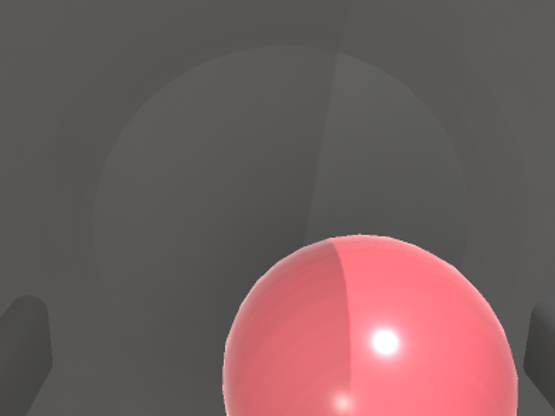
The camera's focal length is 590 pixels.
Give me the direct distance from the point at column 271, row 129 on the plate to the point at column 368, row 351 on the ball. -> 6.8 centimeters
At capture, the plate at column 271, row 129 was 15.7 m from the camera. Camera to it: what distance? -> About 15.7 centimeters, going by the photo. Is 15.7 m a typo?
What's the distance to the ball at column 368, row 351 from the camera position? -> 11.2 centimeters
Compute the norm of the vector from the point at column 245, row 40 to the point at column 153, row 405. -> 11.1 centimeters
